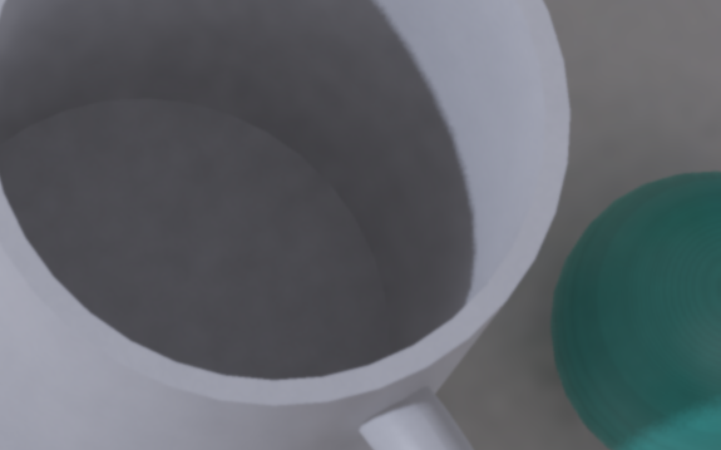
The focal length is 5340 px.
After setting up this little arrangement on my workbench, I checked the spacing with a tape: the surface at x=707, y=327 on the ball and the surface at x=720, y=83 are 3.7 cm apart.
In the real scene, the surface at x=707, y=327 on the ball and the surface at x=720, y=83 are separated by 3.7 cm, point to point.
